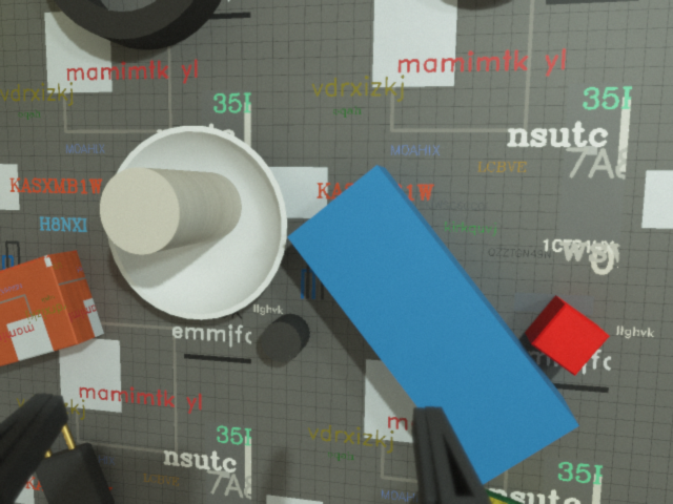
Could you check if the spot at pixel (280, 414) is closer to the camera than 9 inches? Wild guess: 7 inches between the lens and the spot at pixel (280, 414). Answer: nope
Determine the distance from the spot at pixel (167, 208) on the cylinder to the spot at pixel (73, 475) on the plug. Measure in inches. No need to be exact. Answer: approx. 8 inches
